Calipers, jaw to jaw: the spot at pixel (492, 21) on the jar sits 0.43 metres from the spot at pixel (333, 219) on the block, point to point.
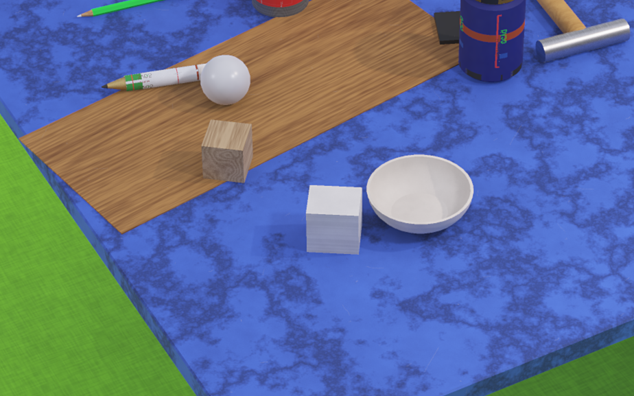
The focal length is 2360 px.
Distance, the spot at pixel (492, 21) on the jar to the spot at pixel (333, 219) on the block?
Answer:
0.43 metres
